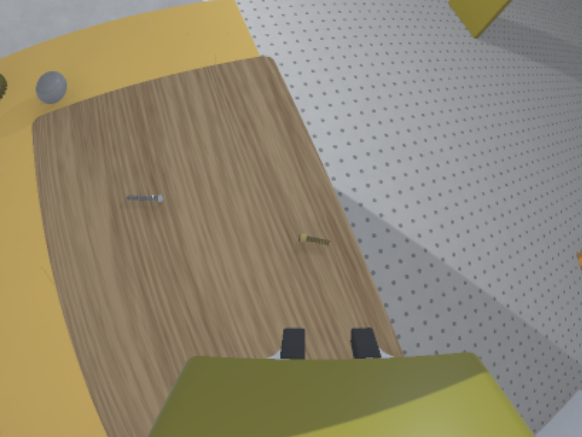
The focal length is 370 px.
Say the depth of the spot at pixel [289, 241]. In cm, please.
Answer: 37.8
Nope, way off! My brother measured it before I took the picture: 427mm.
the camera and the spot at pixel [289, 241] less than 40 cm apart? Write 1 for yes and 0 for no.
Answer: 0
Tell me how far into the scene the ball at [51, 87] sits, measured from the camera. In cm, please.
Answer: 38.1
